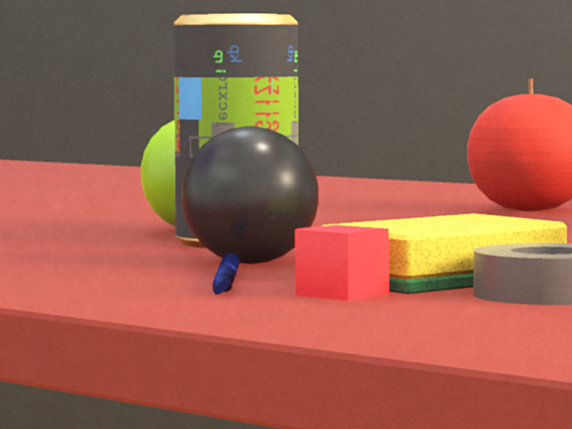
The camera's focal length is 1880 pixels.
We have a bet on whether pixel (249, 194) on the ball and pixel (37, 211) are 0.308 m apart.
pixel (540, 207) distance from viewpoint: 1.199 m
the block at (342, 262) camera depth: 0.774 m
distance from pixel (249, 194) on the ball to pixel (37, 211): 0.381 m
